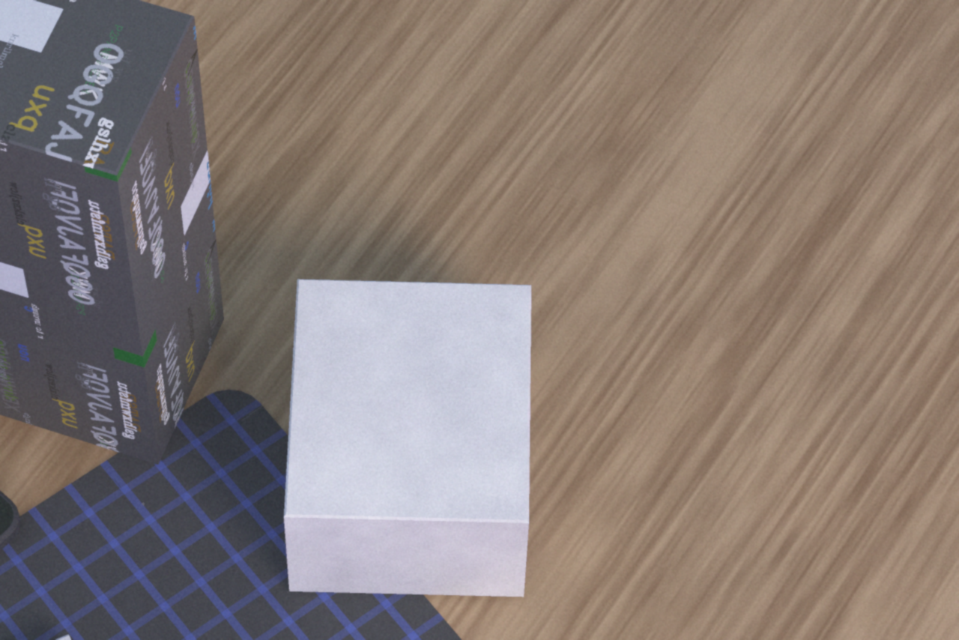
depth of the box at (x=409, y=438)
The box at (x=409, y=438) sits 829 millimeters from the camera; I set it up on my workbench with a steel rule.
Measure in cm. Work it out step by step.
Depth = 82.9 cm (given)
No estimate is needed, so the answer is 82.9 cm.
